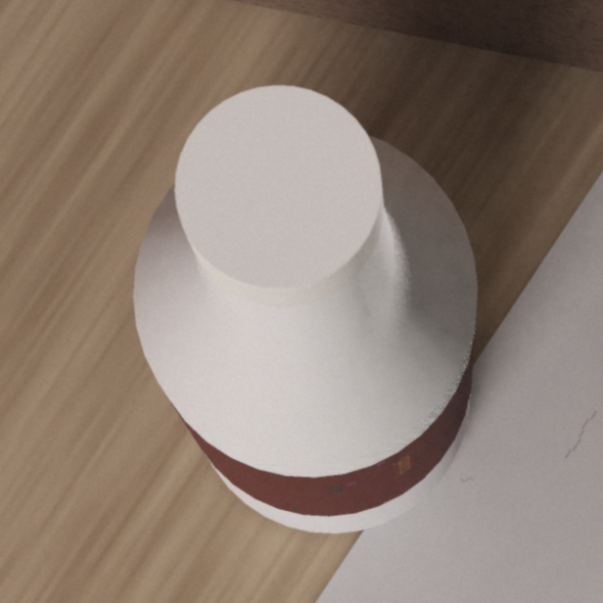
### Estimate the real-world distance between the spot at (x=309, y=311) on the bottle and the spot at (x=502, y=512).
Estimated: 0.208 m.

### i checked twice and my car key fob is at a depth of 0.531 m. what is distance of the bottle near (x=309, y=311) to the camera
Roughly 0.479 m from the viewpoint.

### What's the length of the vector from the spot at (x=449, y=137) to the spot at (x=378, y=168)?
Close to 0.239 m.

